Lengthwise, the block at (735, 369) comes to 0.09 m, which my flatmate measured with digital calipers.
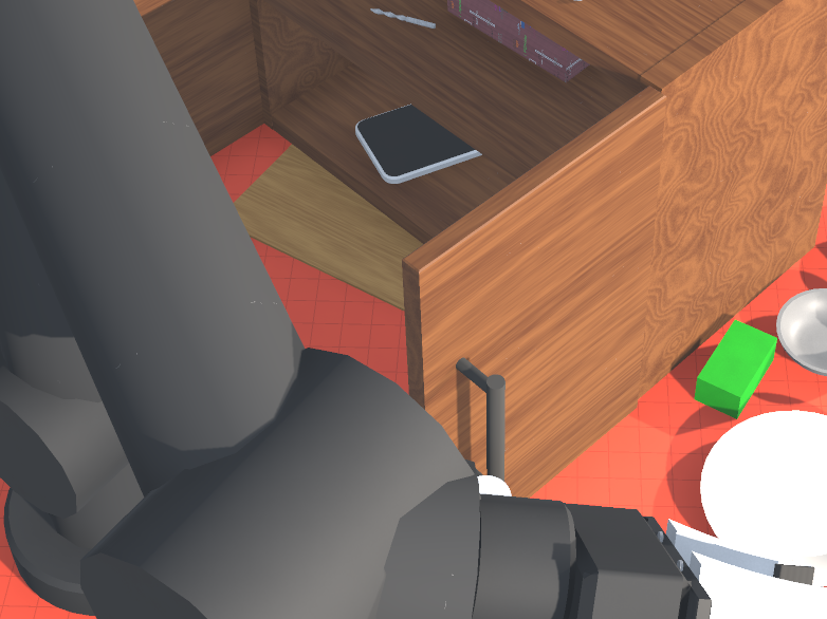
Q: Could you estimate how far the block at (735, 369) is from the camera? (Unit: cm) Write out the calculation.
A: Actual size: about 9.0 cm (as stated)
Edge pixels: (711, 407), (759, 329)
Size in the image = sqrt((759 - 711)^2 + (407 - 329)^2) = 92 px
Focal length: about 1720 px
Distance from the camera = focal length * actual size / size in the image = 1720 * 9.0 / 92 = 168.3 cm
